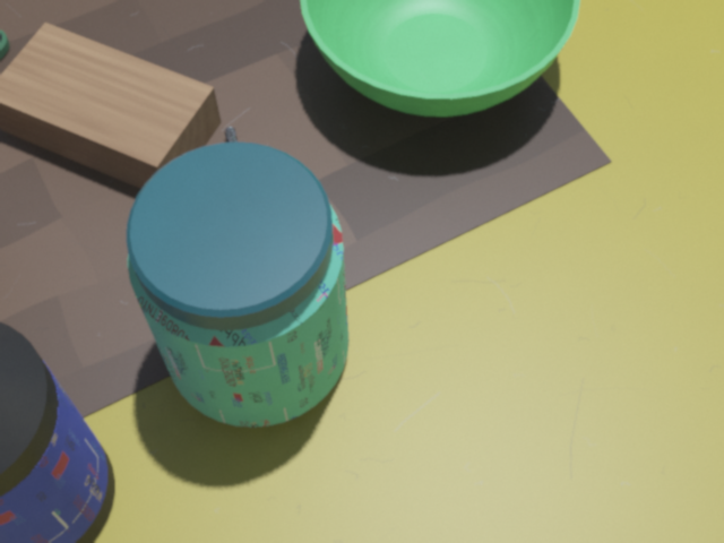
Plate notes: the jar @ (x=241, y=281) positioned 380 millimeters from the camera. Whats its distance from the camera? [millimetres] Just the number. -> 380
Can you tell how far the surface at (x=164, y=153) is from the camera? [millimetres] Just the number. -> 510
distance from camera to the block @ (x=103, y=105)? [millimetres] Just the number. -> 525
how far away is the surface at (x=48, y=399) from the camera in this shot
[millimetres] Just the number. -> 364
